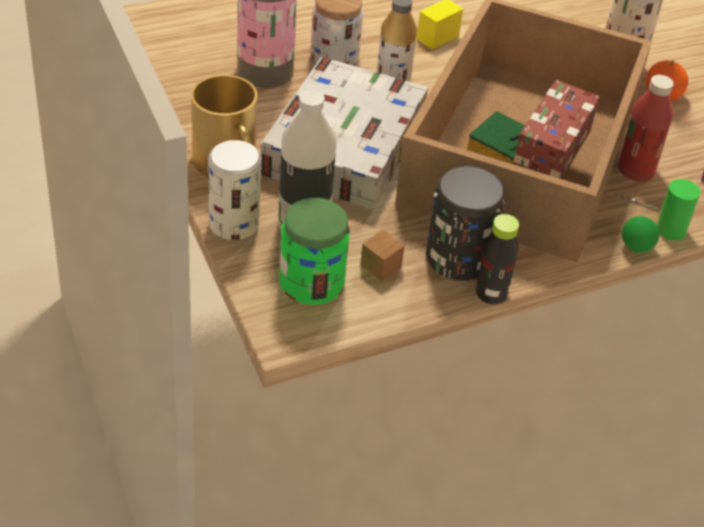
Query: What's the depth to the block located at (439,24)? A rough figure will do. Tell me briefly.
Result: The depth of the block located at (439,24) is 1.9 m.
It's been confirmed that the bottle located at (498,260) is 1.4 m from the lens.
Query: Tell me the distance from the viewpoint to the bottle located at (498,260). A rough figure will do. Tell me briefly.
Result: The bottle located at (498,260) sits 1.4 m from the camera.
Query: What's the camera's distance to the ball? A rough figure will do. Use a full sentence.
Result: Relative to the camera, the ball sits at a depth of 1.5 m.
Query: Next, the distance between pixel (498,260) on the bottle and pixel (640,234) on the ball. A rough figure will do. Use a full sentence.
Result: Taking depth into account, pixel (498,260) on the bottle and pixel (640,234) on the ball are 0.2 m apart.
